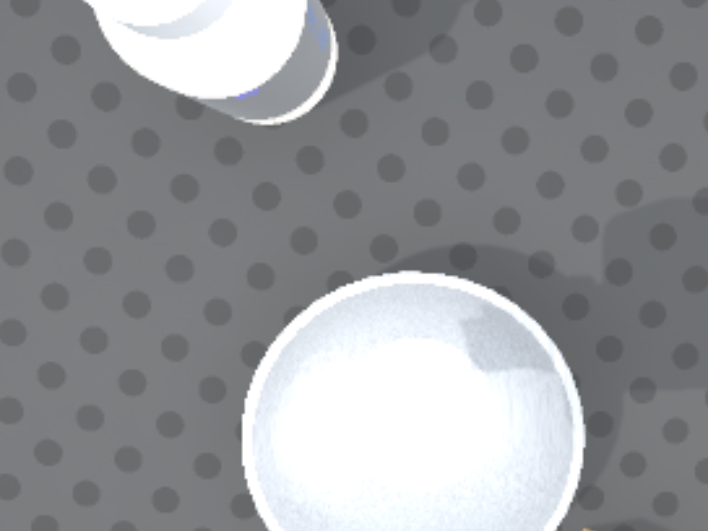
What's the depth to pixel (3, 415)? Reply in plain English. Pixel (3, 415) sits 282 mm from the camera.
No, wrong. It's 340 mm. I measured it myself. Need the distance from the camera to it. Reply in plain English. In camera coordinates, pixel (3, 415) has a depth of 340 mm.
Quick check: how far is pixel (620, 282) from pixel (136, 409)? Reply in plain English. As the crow flies, pixel (620, 282) to pixel (136, 409) is 196 mm.
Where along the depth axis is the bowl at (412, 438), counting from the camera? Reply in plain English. Relative to the camera, the bowl at (412, 438) sits at a depth of 321 mm.
